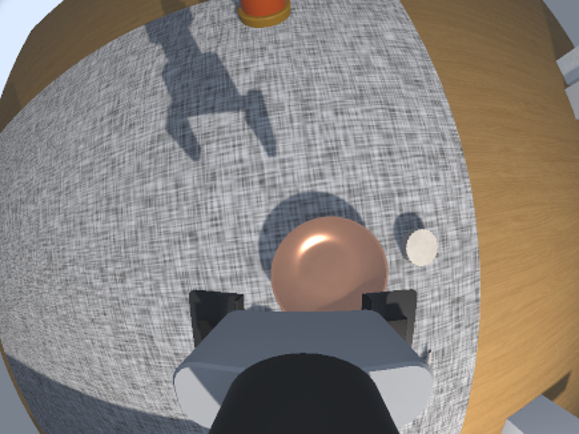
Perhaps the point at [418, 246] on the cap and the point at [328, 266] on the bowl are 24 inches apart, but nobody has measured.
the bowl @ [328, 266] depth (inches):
10.9
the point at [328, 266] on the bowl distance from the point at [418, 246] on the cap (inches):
4.4
